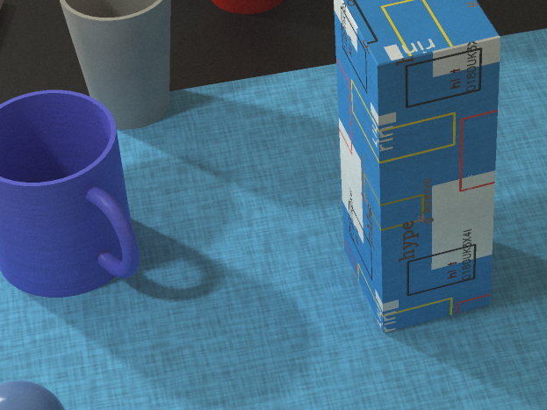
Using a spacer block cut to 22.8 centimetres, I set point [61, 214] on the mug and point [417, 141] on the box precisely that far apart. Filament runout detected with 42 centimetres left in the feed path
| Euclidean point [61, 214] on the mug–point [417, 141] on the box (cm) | 22.8 |
